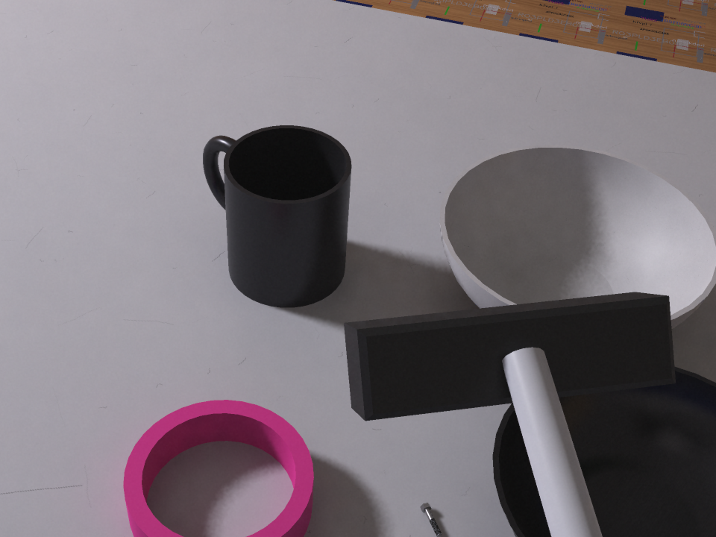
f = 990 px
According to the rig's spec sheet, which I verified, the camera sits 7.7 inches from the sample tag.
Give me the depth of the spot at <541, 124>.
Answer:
30.1 inches
